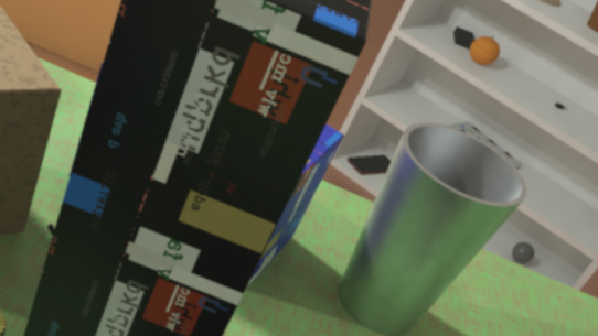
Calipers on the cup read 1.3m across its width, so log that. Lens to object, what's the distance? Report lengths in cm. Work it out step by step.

1.3m can't be right, so I'll go by the picture.
Physical size ≈ 6.0 cm
Edge pixels: (378, 194), (464, 268)
Apparent size = √((464 - 378)² + (268 - 194)²) = 113 px
Focal length ≈ 900 px
Distance from the camera = focal length · physical size / apparent size = 900 · 6.0 / 113 = 47.8 cm
